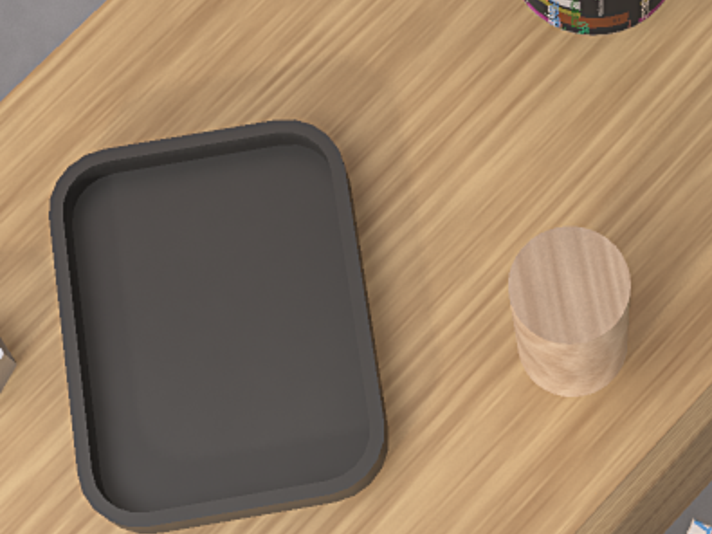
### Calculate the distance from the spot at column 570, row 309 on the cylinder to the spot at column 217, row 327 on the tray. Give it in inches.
6 inches

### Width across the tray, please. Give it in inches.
4.4 inches

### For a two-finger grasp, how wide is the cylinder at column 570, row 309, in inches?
1.5 inches

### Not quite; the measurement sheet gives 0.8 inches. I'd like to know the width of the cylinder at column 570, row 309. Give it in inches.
0.8 inches

